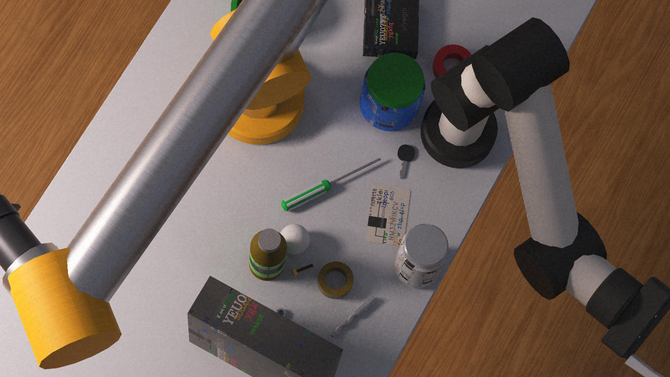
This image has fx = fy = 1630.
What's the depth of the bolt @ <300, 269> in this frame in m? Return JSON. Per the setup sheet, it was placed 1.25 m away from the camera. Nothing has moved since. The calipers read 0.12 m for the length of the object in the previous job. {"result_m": 1.25}
